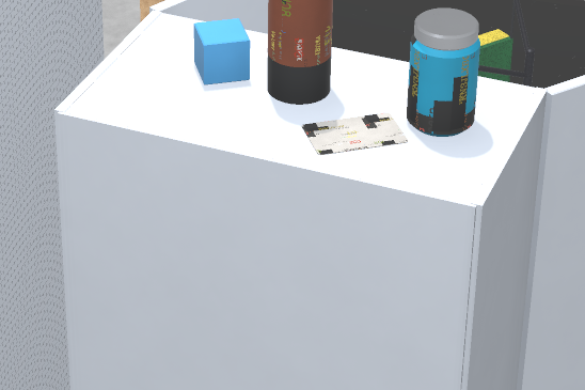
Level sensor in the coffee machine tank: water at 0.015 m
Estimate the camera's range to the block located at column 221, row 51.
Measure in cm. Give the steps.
Actual size ~ 5.3 cm
Edges: (195, 54), (249, 48)
Apparent size = sqrt((249 - 195)**2 + (54 - 48)**2) = 54 px
Focal length ~ 1860 px
Depth = focal length * actual size / apparent size = 1860 * 5.3 / 54 = 182.6 cm
